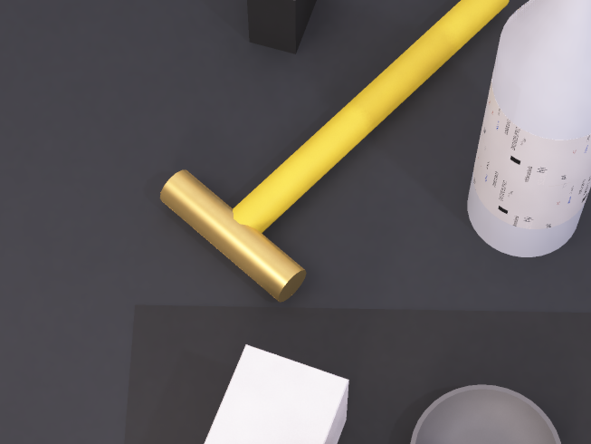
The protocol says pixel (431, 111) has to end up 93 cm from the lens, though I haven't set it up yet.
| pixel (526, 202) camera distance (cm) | 92.9 |
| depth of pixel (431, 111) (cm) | 104.8 |
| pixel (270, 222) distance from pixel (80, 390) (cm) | 16.7 |
